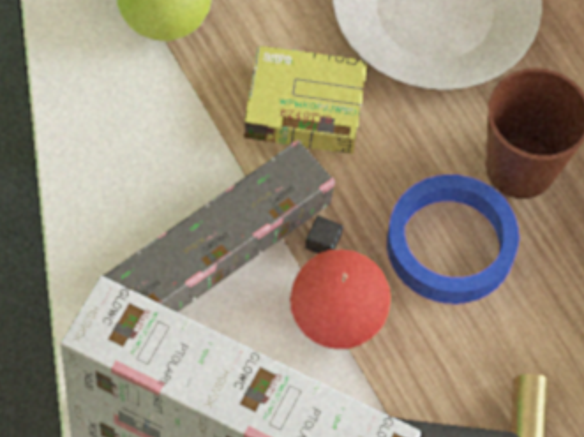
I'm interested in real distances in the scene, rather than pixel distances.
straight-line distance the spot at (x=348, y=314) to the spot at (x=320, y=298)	0.9 inches
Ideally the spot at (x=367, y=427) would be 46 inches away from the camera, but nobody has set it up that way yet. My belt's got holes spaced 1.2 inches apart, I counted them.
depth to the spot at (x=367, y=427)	45.5 inches
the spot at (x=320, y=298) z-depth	56.4 inches
